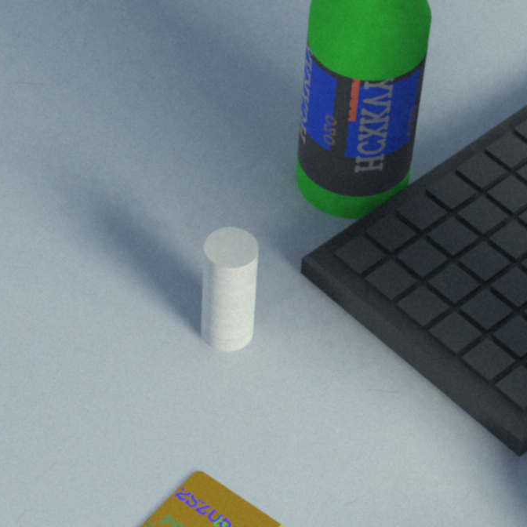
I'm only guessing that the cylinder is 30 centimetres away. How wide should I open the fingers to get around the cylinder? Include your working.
Distance: about 88.6 cm
Edges: (202, 288), (255, 290)
Span in the image = sqrt((255 - 202)^2 + (290 - 288)^2) = 53 px
Focal length: about 2150 px
Physical span = distance * span in the image / focal length = 88.6 * 53 / 2150 = 2.2 cm
